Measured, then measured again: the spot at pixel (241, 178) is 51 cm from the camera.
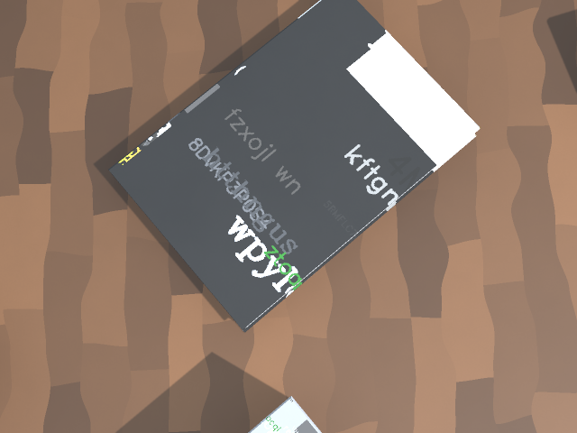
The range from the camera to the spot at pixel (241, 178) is 51 cm.
